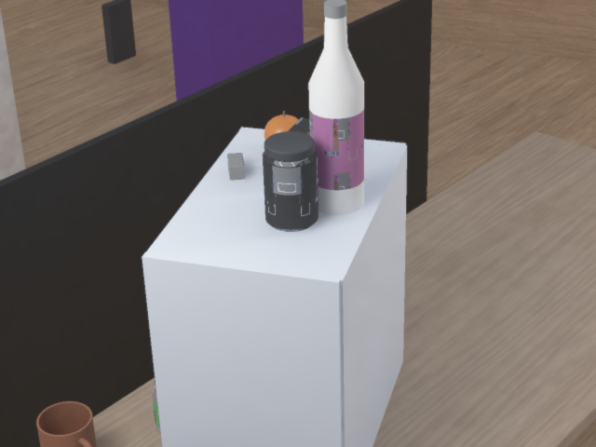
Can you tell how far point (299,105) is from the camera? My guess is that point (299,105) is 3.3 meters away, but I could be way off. about 2.69 meters
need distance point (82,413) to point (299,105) about 1.04 meters
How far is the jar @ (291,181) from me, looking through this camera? about 1.63 meters
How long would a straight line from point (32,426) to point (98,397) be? about 0.17 meters
